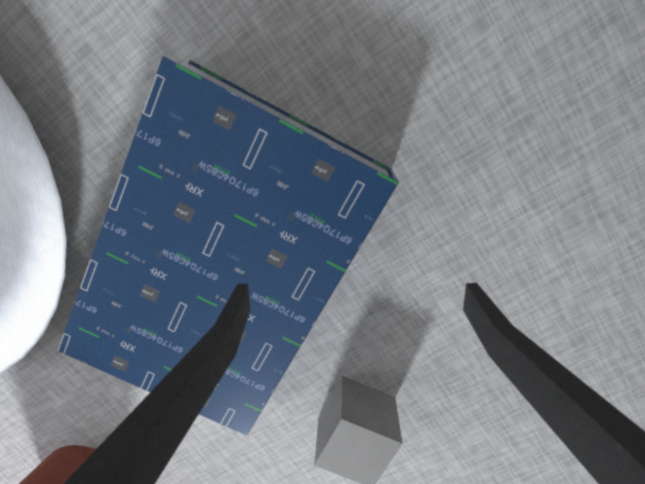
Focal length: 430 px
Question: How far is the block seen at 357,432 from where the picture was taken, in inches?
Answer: about 9.8 in

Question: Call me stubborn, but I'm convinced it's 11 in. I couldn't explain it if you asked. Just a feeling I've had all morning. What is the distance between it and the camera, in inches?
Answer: about 9.8 in

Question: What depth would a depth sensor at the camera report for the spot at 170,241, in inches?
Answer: about 8.5 in

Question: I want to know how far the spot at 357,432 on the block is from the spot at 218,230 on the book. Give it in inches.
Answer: about 5.5 in

